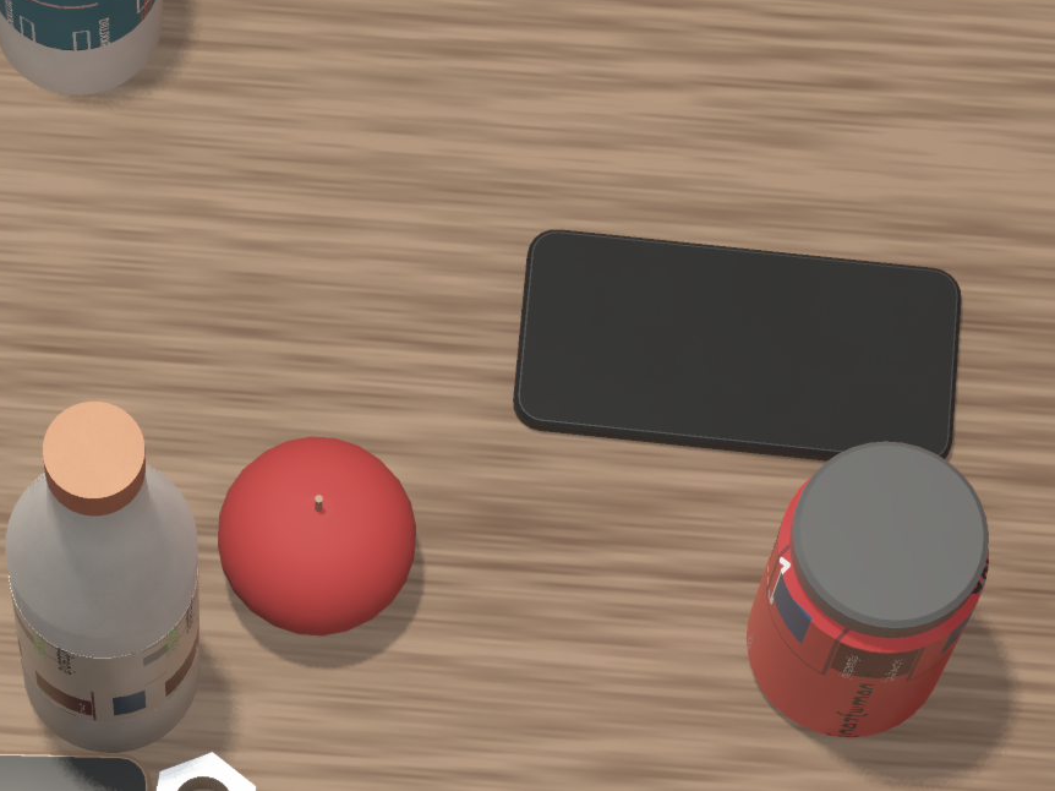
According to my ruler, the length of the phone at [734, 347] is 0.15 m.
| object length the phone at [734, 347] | 0.15 m |
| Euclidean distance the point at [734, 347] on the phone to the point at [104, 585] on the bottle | 0.29 m |
